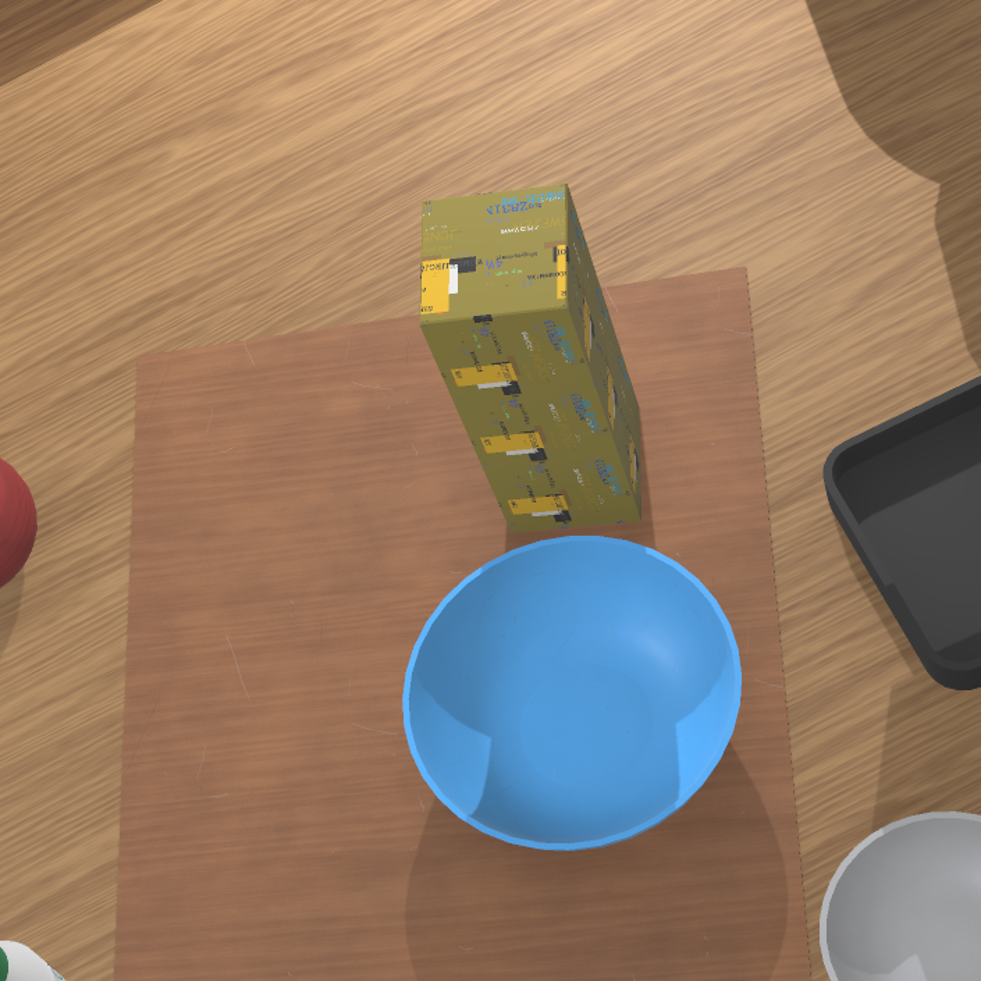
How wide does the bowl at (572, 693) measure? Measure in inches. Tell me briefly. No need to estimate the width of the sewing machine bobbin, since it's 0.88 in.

Approximately 6.2 in.

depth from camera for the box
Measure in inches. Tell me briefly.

That's 45.1 in.

